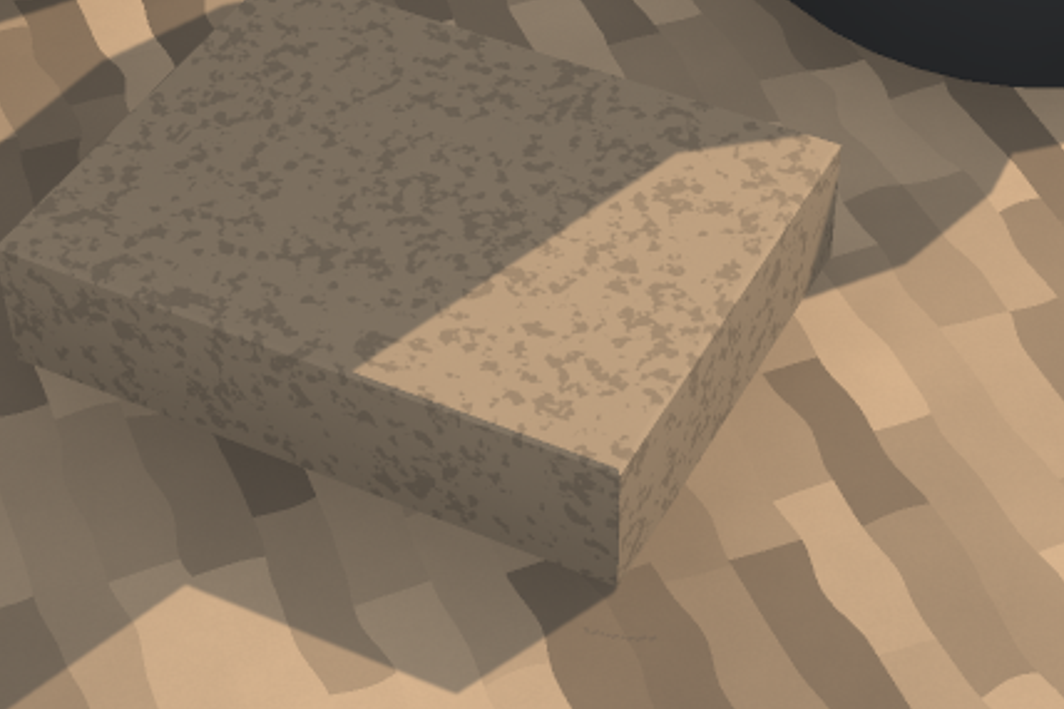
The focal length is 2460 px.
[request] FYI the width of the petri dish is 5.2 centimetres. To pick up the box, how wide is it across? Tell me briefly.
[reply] Maybe 13.6 centimetres.
